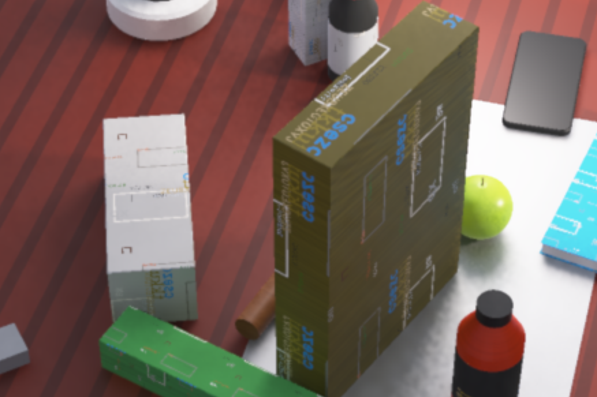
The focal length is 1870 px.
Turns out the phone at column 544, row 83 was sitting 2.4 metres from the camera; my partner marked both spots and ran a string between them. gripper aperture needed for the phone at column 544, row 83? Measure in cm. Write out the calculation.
Depth = 240.0 cm (as stated)
Edges: (511, 77), (579, 89)
Span in the image = √((579 - 511)² + (89 - 77)²) = 69 px
Actual span = depth · span in the image / focal length = 240.0 · 69 / 1870 = 8.9 cm
